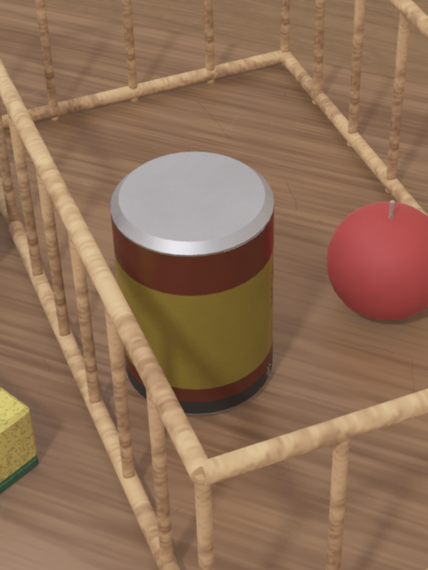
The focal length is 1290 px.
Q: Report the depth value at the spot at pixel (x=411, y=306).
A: It's 64.6 centimetres away.
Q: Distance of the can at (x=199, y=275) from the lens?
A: I'd estimate 56.1 centimetres.
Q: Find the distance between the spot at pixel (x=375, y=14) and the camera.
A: It's about 256.3 centimetres away.
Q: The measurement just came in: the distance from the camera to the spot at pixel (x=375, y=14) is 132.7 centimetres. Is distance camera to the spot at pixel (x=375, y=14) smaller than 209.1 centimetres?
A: yes
